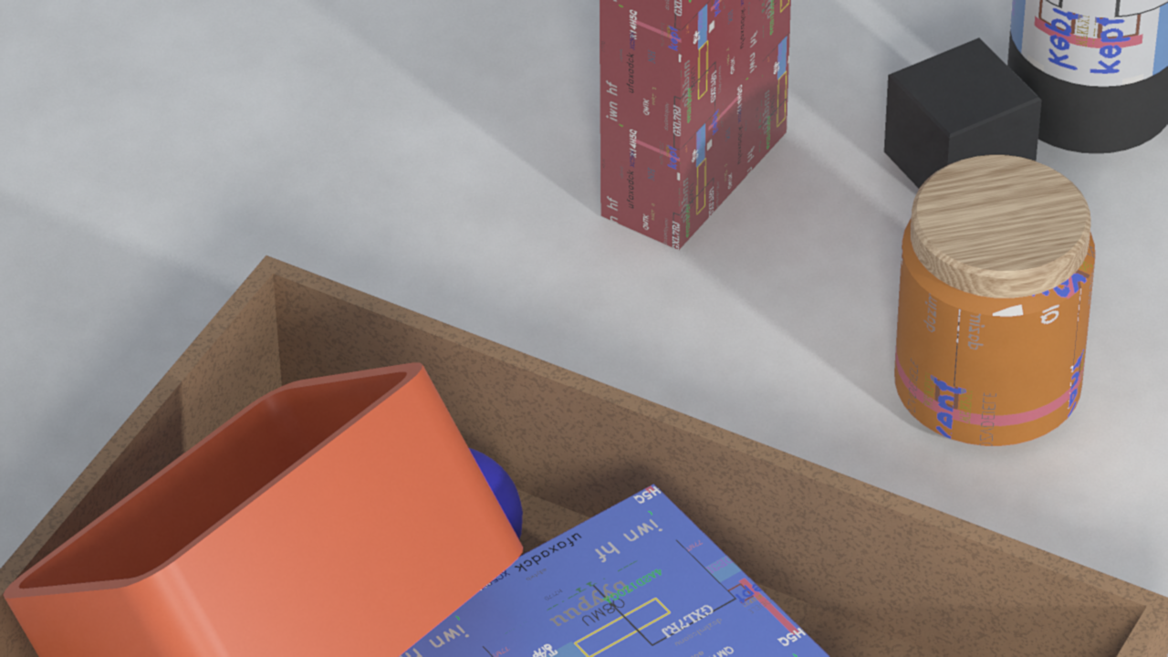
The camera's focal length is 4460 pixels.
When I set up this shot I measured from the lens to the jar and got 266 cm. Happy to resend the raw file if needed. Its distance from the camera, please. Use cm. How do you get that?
Distance from the camera: about 266.0 cm (your figure)
There's nothing to calculate: the depth is 266.0 cm.
